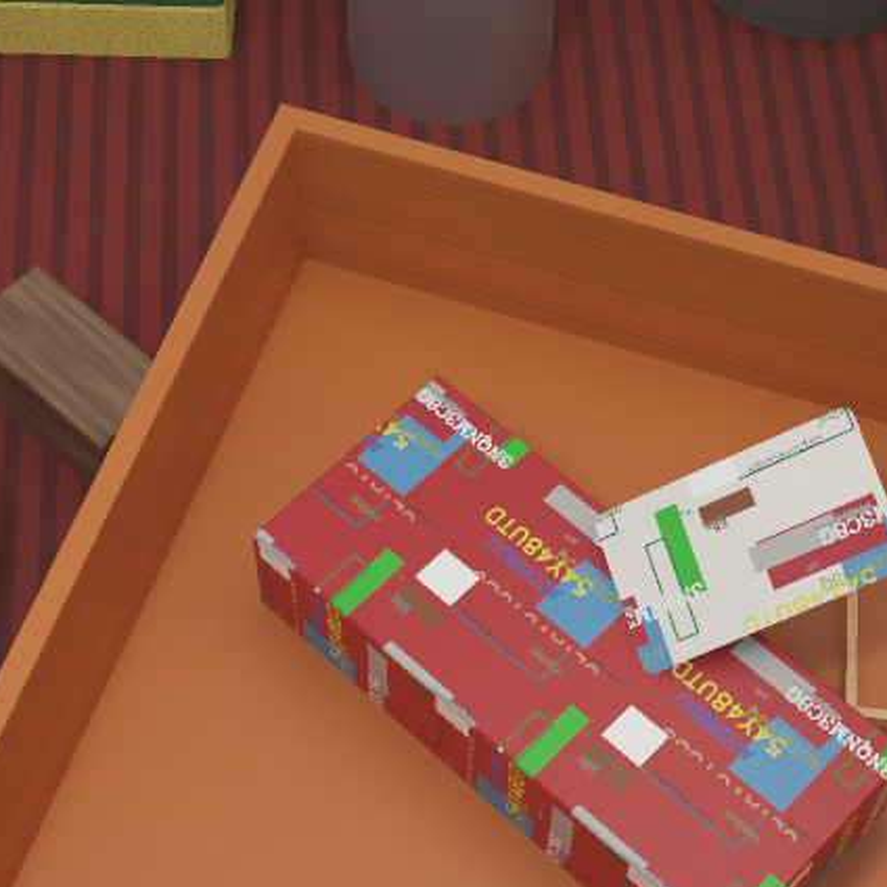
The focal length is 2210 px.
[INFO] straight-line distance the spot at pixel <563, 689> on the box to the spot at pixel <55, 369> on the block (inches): 8
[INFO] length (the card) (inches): 3.3
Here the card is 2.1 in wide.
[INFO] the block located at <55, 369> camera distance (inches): 28.4
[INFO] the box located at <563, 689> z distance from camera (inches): 25.9
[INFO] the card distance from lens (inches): 25.8
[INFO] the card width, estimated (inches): 2.1
